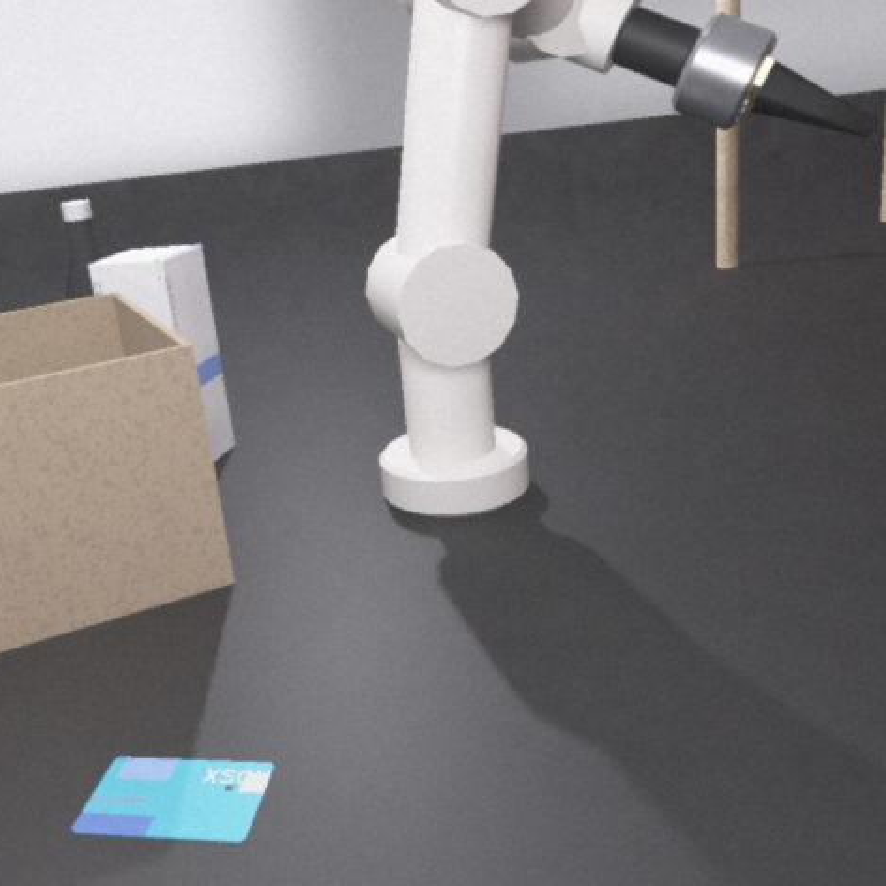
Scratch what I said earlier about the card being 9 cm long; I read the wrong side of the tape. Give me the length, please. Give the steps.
Depth ≈ 47.7 cm
Opposite edges: (92, 796), (259, 802)
Span in the image = √((259 − 92)² + (802 − 796)²) = 167 px
Focal length ≈ 990 px
True span = depth × span in the image ÷ focal length = 47.7 × 167 ÷ 990 = 8.0 cm
